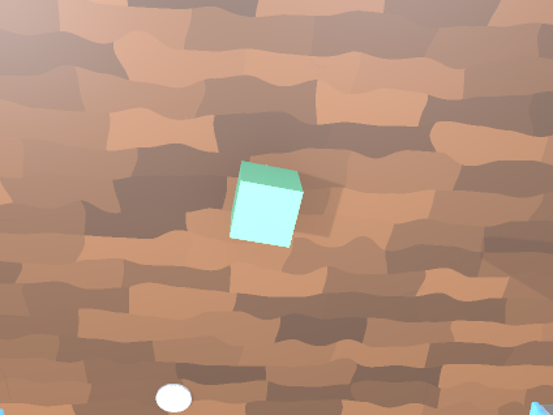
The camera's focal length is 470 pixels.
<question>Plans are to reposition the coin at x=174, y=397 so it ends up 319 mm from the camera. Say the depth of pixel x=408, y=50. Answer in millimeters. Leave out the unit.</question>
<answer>241</answer>
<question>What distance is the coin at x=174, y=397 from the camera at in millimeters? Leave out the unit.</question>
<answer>322</answer>
